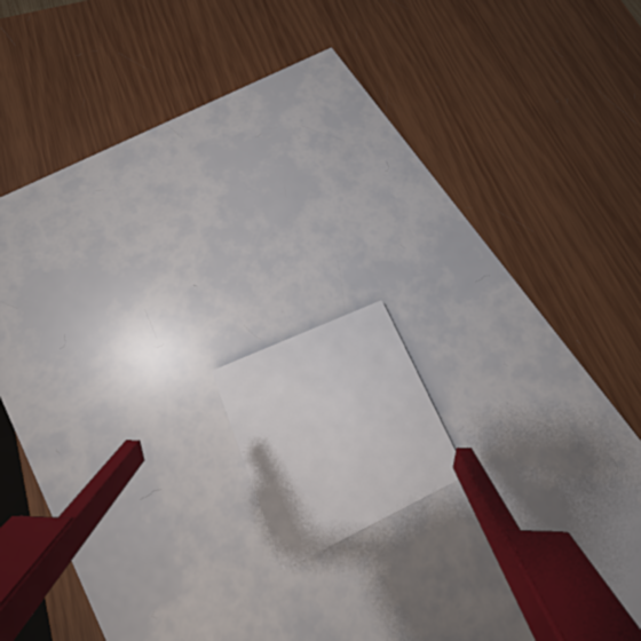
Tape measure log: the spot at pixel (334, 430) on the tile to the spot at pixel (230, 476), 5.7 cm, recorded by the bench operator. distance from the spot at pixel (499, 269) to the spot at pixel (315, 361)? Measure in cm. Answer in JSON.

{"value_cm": 12.5}

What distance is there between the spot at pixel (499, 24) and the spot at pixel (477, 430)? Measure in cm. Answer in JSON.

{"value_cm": 29.5}

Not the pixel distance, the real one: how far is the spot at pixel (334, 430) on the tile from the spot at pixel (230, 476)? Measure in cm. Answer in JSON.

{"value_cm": 5.7}

